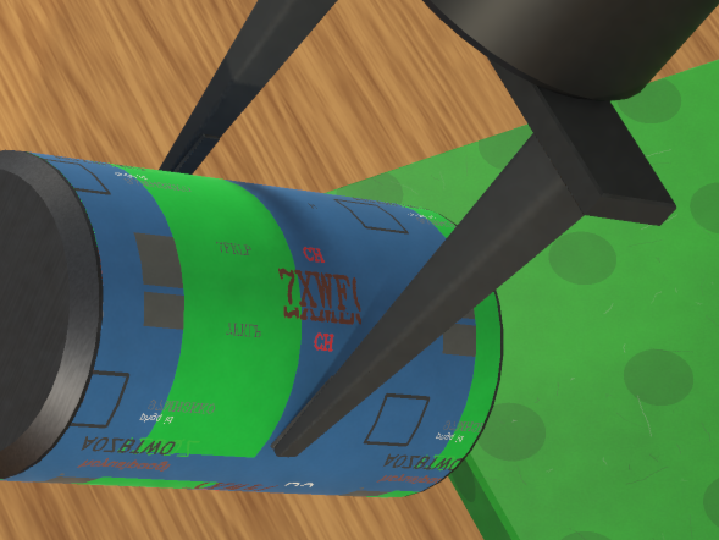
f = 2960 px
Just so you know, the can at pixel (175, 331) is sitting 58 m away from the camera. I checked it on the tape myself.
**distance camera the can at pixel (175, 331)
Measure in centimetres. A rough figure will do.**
That 58 m doesn't fit this picture. I'd estimate 58 cm.

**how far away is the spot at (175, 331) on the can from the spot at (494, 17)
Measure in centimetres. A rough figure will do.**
9 cm.

